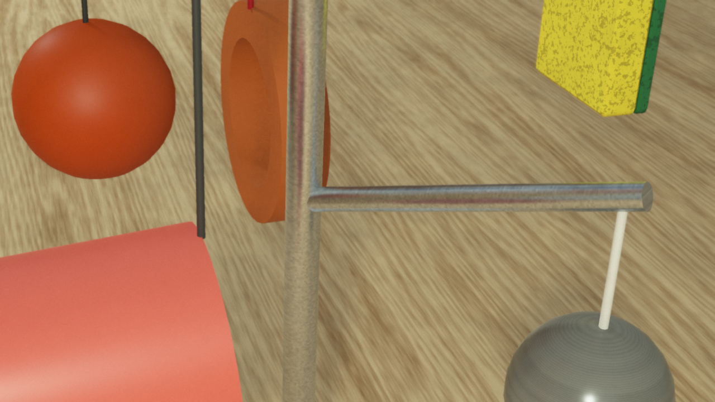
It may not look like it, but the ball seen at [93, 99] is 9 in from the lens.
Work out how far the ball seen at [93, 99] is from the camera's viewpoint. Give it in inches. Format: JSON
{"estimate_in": 9}
